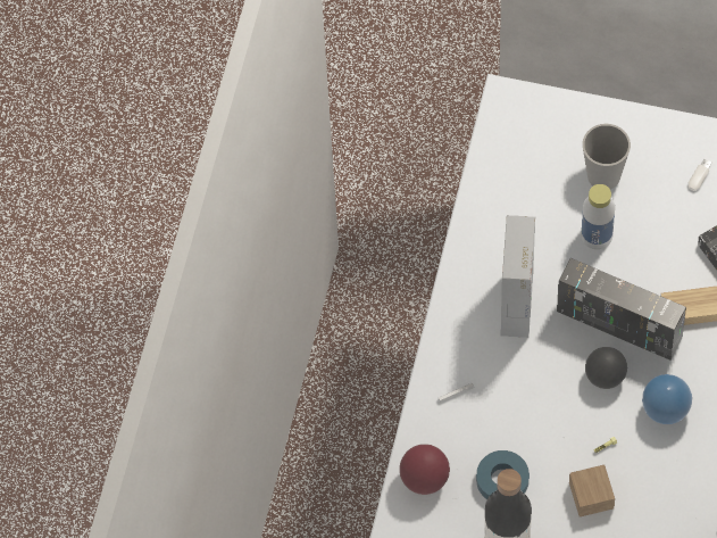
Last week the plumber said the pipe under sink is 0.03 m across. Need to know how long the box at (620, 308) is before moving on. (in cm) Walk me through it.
Distance from the camera ~ 469.4 cm
Endpoints: (558, 282), (682, 335)
Size in pixels = sqrt((682 - 558)**2 + (335 - 282)**2) = 135 px
Focal length ~ 3520 px
True size = distance from the camera * size in pixels / focal length = 469.4 * 135 / 3520 = 18.0 cm
